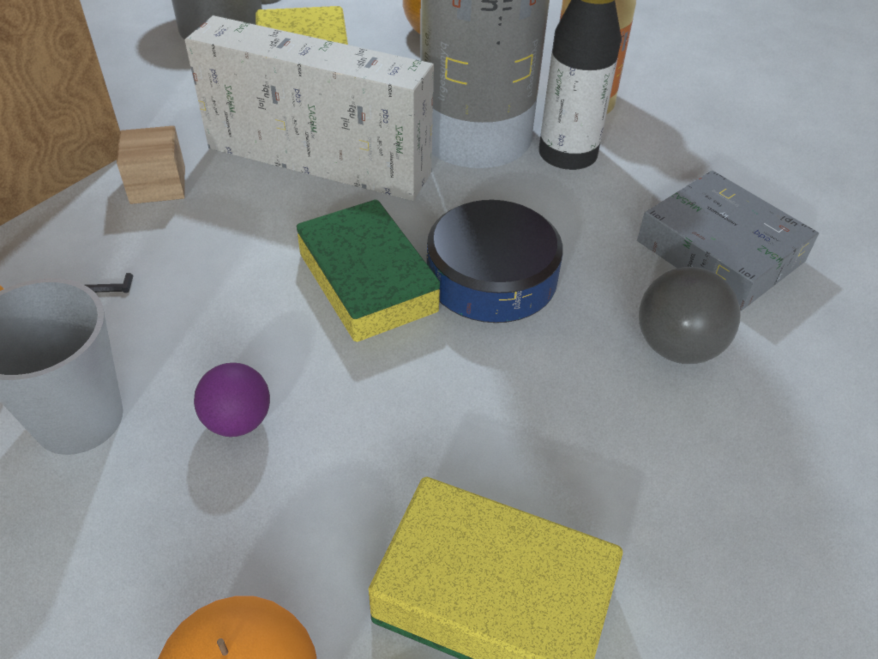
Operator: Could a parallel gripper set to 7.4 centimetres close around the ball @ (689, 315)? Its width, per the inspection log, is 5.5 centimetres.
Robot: yes
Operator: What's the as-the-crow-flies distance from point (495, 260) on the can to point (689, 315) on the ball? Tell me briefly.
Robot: Straight line: 11.9 centimetres.
